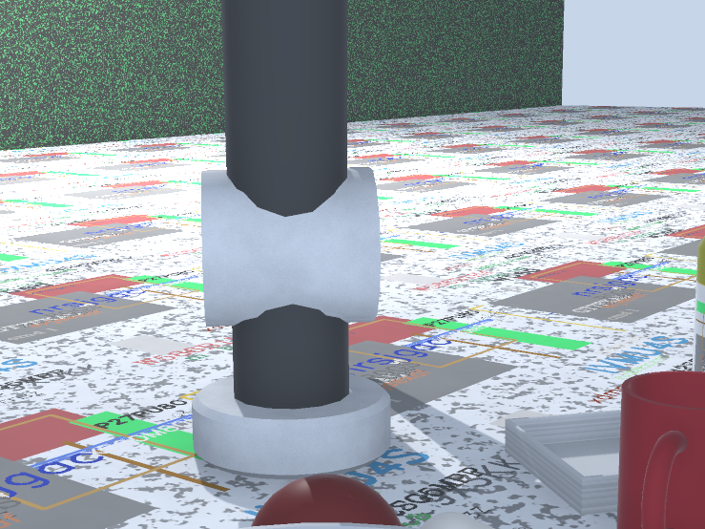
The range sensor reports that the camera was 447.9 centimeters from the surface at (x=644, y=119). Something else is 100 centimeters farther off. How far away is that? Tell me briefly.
Going by the figure you gave, it's 547.9 centimeters.

